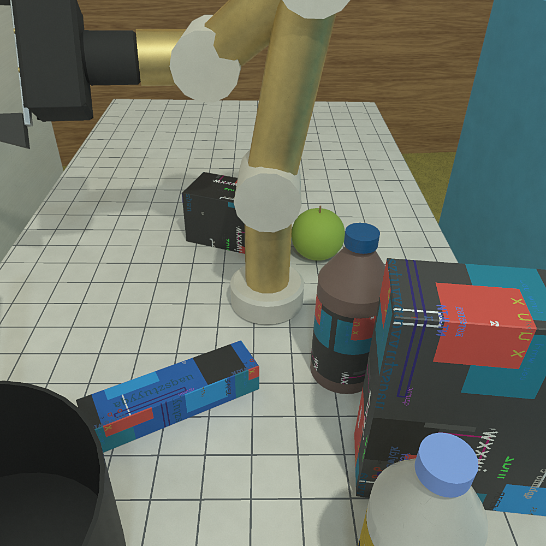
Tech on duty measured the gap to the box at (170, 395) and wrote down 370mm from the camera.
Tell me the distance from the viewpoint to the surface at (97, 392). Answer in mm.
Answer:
roughly 370mm
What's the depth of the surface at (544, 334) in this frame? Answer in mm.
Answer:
roughly 241mm
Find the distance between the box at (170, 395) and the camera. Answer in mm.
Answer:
370mm
